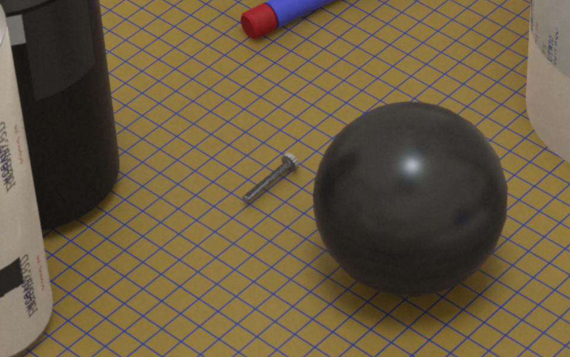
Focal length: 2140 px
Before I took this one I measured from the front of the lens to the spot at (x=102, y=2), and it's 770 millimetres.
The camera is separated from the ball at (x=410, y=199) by 619 millimetres.
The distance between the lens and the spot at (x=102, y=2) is 770 millimetres.
